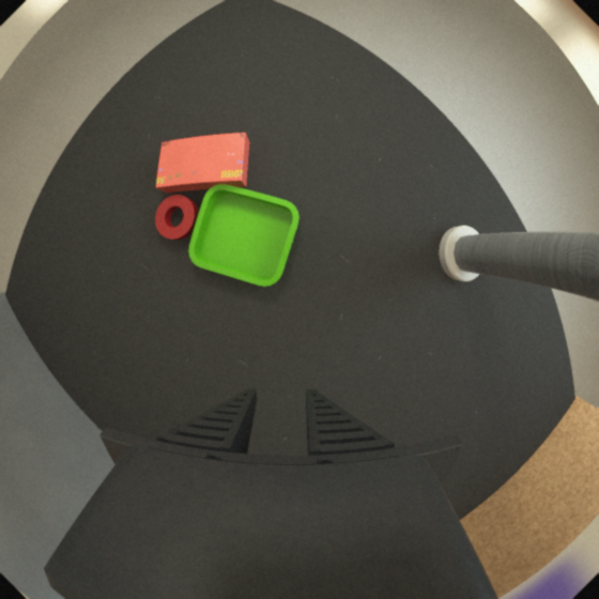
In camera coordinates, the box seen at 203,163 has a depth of 28.9 centimeters.
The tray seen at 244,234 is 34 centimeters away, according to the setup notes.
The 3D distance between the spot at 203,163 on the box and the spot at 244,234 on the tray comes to 11.8 centimeters.
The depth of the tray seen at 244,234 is 34 centimeters.
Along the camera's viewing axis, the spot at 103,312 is 35.5 centimeters out.
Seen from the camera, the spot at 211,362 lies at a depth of 37.4 centimeters.
